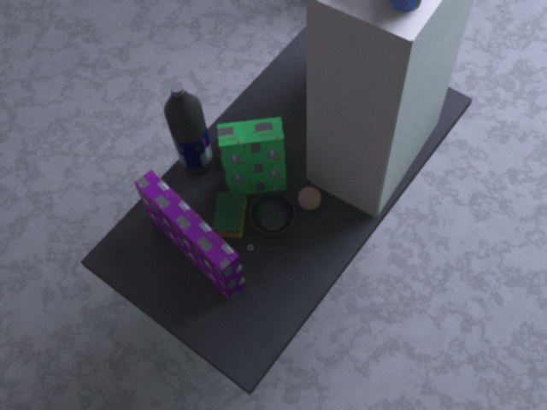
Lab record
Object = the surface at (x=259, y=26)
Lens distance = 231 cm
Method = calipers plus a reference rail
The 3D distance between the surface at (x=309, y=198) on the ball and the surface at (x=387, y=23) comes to 48 cm.
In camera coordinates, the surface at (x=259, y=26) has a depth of 231 cm.
